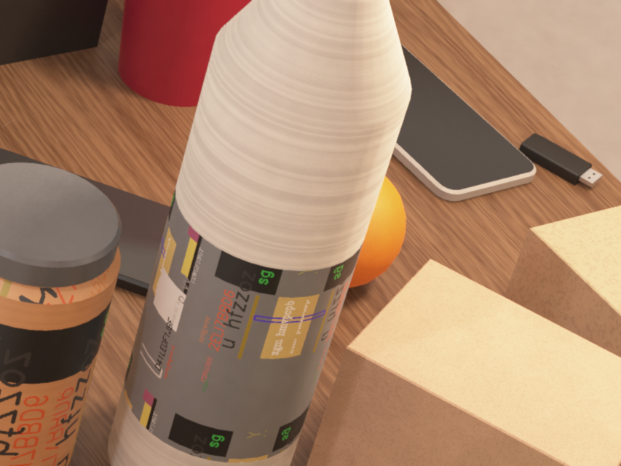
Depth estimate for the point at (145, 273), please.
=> Approximately 50 inches.
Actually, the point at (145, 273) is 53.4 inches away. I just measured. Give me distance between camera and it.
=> 53.4 inches.
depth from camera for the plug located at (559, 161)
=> Approximately 61.3 inches.
